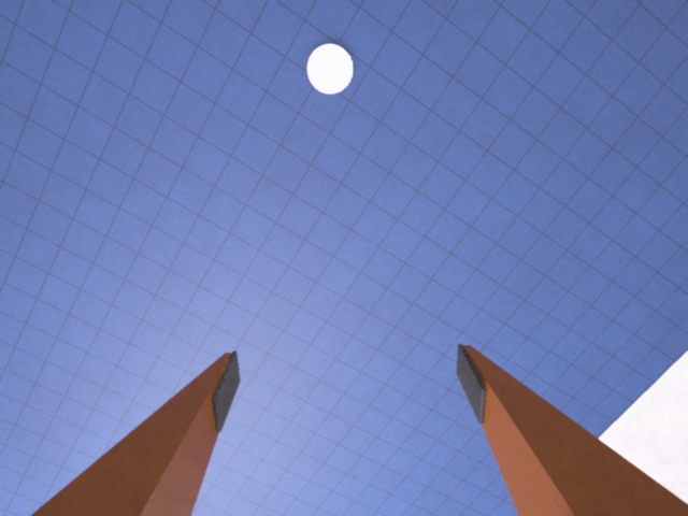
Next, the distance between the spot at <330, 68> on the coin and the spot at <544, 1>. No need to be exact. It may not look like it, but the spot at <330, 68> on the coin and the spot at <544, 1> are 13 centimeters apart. 13 centimeters
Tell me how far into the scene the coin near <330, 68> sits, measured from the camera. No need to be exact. 26 centimeters
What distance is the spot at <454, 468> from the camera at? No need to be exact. 37 centimeters
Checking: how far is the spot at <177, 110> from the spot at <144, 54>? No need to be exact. 3 centimeters
